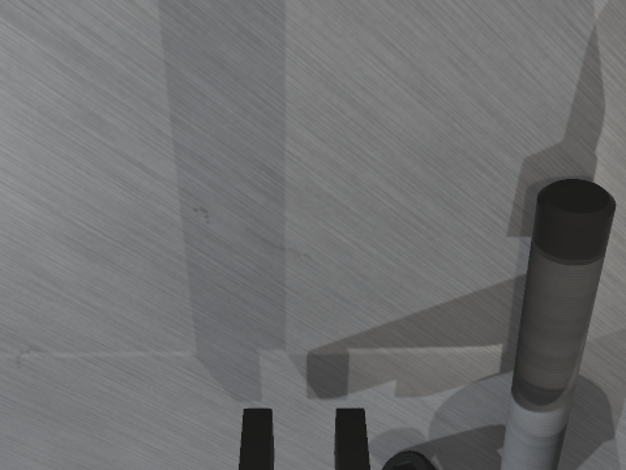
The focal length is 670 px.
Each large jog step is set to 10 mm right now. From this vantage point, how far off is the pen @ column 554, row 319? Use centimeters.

10.6 centimetres.

